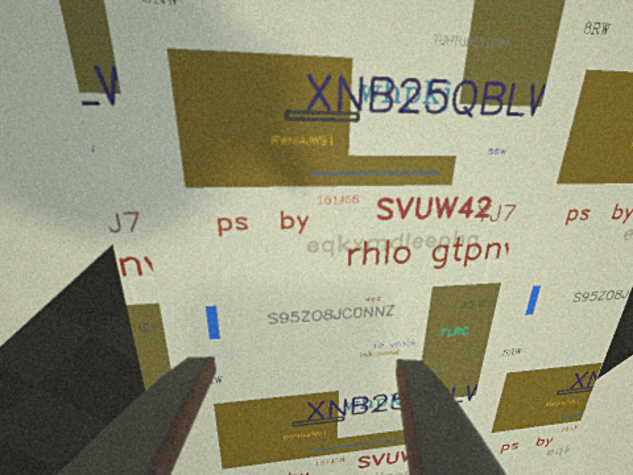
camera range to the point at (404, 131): 0.13 metres
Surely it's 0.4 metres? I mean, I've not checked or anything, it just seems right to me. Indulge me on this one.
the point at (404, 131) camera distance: 0.13 metres
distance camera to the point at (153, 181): 0.13 metres
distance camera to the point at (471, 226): 0.15 metres
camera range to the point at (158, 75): 0.12 metres
